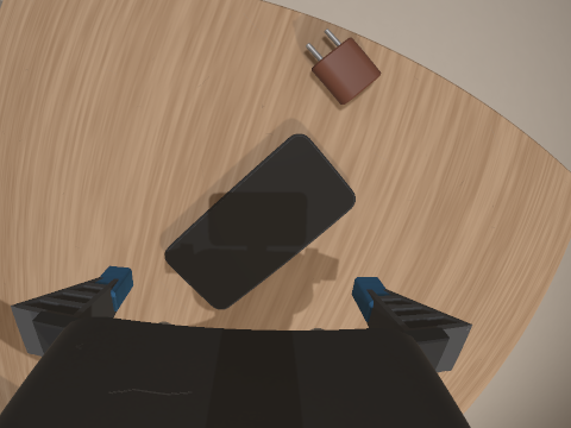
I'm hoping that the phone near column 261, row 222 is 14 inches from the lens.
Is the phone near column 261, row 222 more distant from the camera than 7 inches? yes
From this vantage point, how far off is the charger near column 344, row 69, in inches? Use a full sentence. The depth at the charger near column 344, row 69 is 8 inches.
